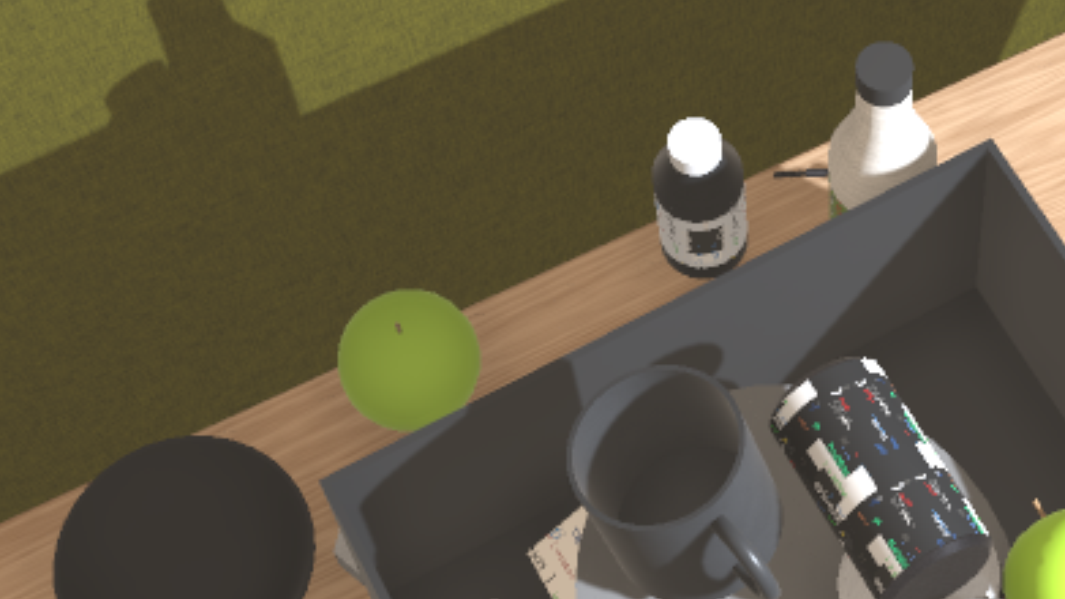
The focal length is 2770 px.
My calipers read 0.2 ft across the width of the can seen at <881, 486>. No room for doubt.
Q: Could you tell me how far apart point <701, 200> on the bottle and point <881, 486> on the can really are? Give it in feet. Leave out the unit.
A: 0.8
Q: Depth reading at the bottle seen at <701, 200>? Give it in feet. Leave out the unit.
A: 4.8
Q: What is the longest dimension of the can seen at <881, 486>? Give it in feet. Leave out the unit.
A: 0.4
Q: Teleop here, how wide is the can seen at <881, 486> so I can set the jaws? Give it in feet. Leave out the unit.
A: 0.2
